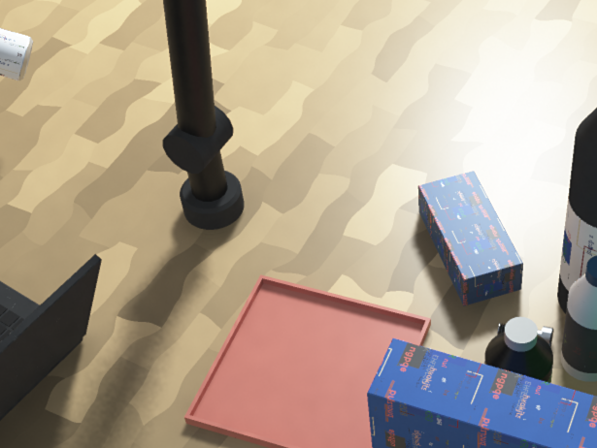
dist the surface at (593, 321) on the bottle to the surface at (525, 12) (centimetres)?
59.9 cm
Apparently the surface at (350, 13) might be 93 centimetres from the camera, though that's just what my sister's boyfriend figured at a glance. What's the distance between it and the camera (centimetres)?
162 cm
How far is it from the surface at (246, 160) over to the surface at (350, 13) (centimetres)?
29.7 cm
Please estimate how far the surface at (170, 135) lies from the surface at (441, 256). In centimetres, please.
32.1 cm
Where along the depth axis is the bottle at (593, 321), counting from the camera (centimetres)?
112.1 cm
